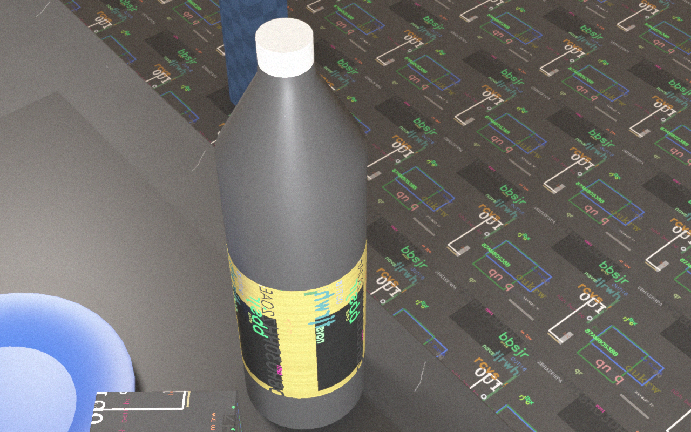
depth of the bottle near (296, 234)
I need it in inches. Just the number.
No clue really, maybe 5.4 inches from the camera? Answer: 22.8
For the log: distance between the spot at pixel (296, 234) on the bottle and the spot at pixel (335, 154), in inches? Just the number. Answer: 2.1
